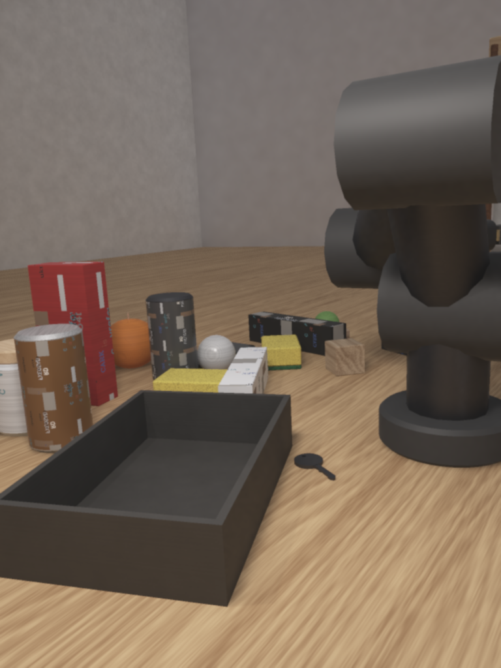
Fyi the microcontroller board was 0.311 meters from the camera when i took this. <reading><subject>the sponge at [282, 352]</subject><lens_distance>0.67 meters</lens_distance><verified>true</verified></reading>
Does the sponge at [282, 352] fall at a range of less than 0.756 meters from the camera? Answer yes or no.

yes

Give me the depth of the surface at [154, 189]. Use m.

3.138 meters

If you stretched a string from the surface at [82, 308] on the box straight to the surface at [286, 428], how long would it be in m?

0.256 meters

